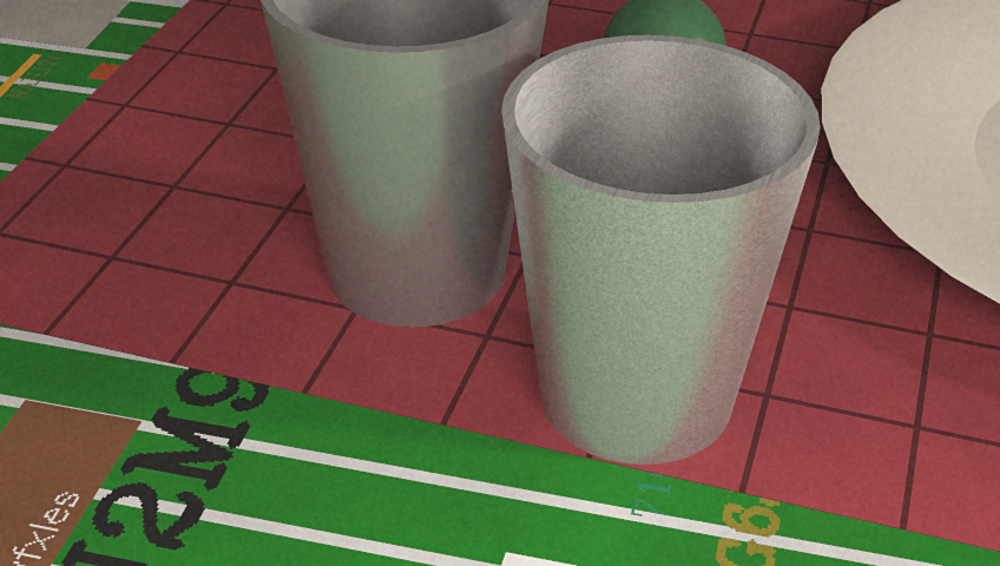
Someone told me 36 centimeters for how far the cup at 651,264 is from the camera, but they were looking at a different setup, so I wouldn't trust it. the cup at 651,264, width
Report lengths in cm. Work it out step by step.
Depth ≈ 34.6 cm
Edge pixels: (522, 265), (789, 229)
Apparent size = √((789 - 522)² + (265 - 229)²) = 269 px
Focal length ≈ 1470 px
Actual size = depth × apparent size / focal length = 34.6 × 269 / 1470 = 6.3 cm
